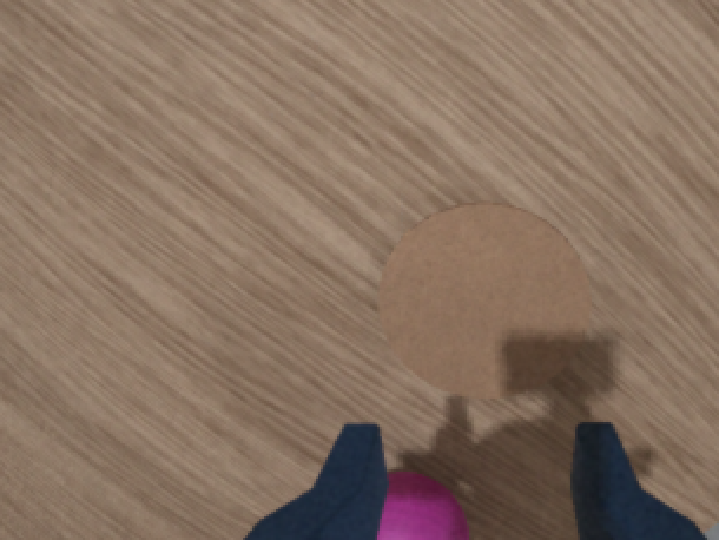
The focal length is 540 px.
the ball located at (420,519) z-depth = 22 cm
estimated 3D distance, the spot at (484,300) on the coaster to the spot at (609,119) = 9.1 cm
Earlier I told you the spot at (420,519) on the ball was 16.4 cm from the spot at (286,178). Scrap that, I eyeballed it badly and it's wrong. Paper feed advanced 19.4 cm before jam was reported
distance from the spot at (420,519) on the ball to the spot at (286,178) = 16 cm
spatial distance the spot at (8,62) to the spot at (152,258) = 14.2 cm
